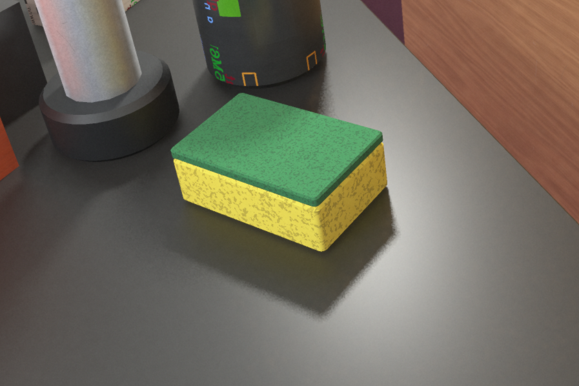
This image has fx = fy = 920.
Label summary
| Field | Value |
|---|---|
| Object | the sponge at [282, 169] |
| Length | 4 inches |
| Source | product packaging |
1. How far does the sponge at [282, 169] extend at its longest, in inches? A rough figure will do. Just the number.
4
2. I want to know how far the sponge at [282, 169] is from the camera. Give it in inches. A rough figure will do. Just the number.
18
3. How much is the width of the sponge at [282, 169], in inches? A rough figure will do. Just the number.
3
